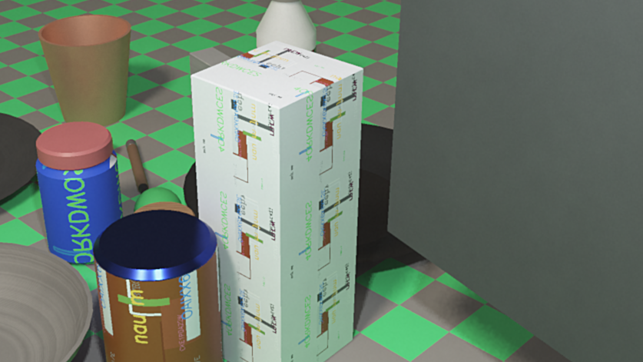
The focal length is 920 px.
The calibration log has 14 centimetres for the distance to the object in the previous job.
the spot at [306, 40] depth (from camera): 85.6 centimetres
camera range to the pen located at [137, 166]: 82.9 centimetres
